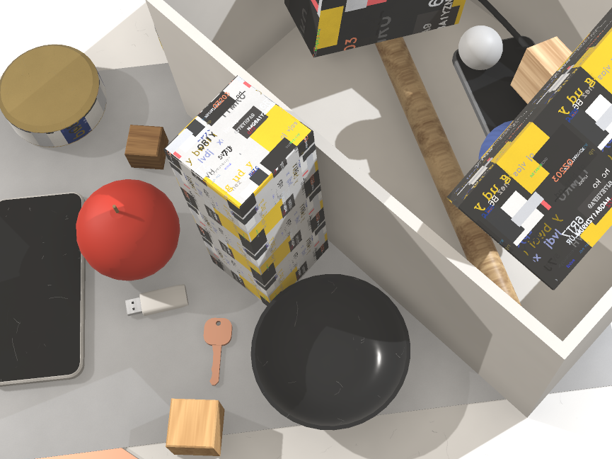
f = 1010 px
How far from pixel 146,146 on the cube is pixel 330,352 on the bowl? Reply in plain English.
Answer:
As the crow flies, pixel 330,352 on the bowl to pixel 146,146 on the cube is 226mm.
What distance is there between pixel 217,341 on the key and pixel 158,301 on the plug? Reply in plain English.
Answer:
Between pixel 217,341 on the key and pixel 158,301 on the plug, the distance is 57mm.
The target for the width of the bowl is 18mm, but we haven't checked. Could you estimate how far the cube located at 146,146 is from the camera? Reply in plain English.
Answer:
Along the camera's viewing axis, the cube located at 146,146 is 829mm out.
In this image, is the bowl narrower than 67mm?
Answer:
no
